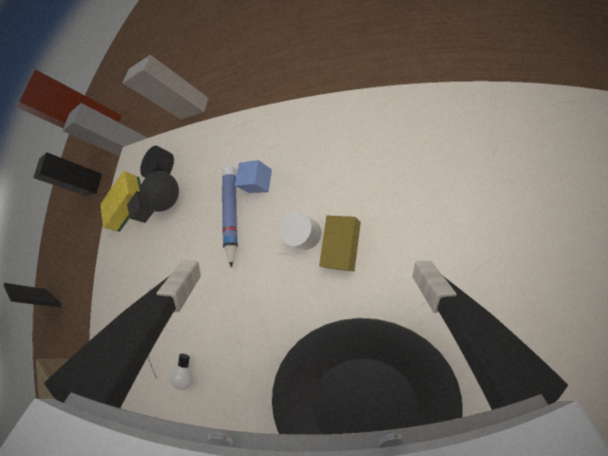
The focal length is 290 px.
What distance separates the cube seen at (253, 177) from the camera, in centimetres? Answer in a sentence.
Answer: In camera coordinates, the cube seen at (253, 177) has a depth of 30.4 centimetres.
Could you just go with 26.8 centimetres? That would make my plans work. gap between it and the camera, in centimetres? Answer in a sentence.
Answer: The camera depth at the cube seen at (253, 177) is 30.4 centimetres.
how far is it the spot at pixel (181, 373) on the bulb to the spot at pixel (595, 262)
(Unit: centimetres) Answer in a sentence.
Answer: The straight-line distance between the spot at pixel (181, 373) on the bulb and the spot at pixel (595, 262) is 44.1 centimetres.
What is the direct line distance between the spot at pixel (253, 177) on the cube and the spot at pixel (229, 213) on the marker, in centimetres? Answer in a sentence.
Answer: A straight line from the spot at pixel (253, 177) on the cube to the spot at pixel (229, 213) on the marker would be 5.2 centimetres long.
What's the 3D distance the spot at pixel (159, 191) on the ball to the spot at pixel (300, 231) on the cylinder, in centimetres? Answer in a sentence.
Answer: The direct distance between the spot at pixel (159, 191) on the ball and the spot at pixel (300, 231) on the cylinder works out to 20.9 centimetres.
